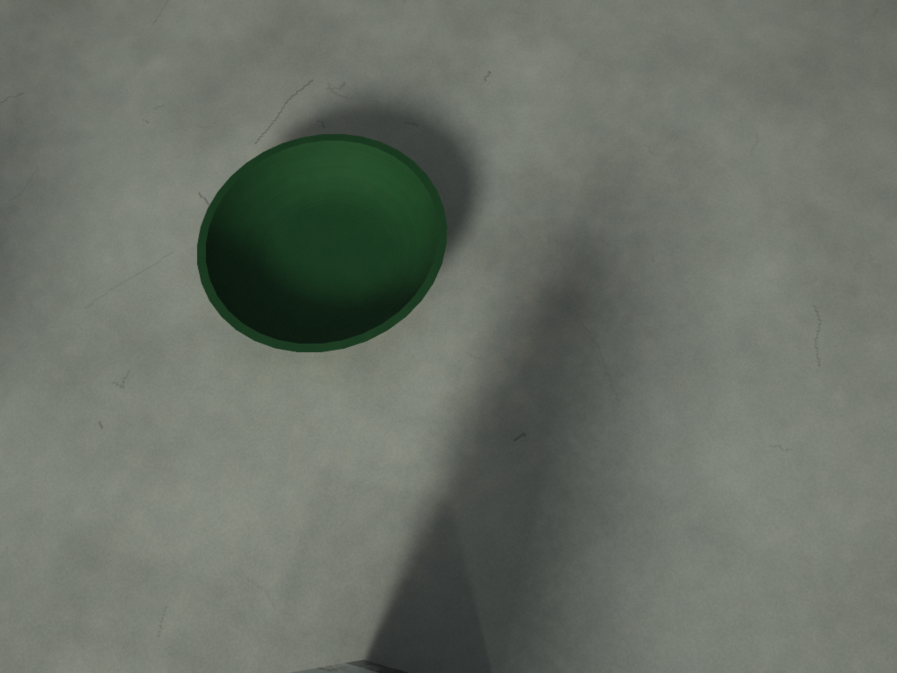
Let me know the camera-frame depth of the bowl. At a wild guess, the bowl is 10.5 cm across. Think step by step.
Physical size ≈ 8.6 cm
Opposite edges: (197, 243), (446, 243)
Size in pixels = 446 - 197 = 249 px
Focal length ≈ 710 px
Depth = focal length * physical size / size in pixels = 710 * 8.6 / 249 = 24.5 cm
